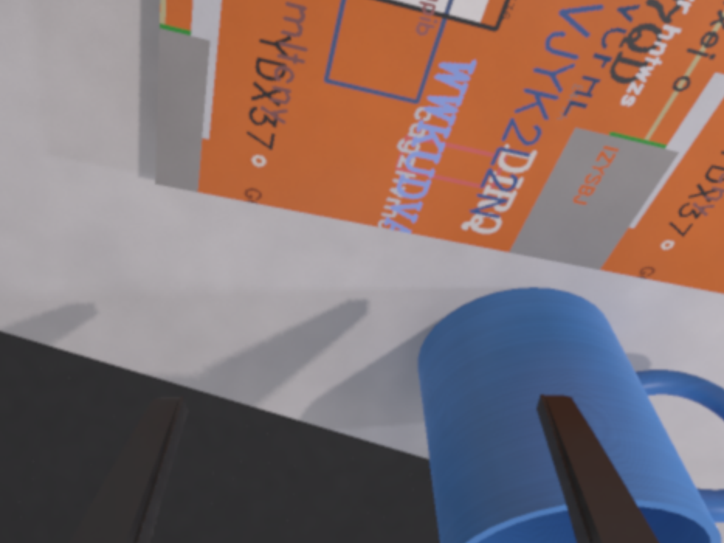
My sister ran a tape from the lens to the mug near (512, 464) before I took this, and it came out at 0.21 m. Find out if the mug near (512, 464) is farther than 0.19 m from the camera yep
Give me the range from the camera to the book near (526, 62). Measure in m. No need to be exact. 0.18
